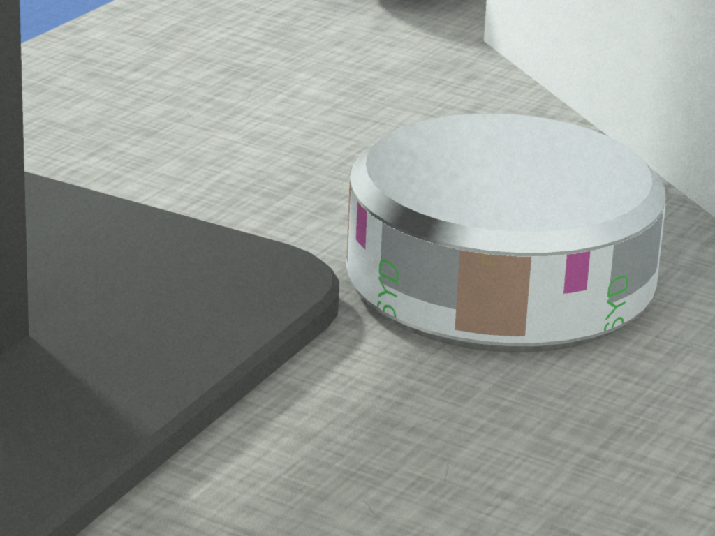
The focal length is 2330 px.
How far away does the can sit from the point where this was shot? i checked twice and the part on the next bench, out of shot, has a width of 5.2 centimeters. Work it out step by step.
Physical span ≈ 8.3 cm
Opposite edges: (348, 221), (660, 244)
Apparent span = sqrt((660 - 348)^2 + (244 - 221)^2) = 313 px
Depth = focal length * physical span / apparent span = 2330 * 8.3 / 313 = 61.8 cm
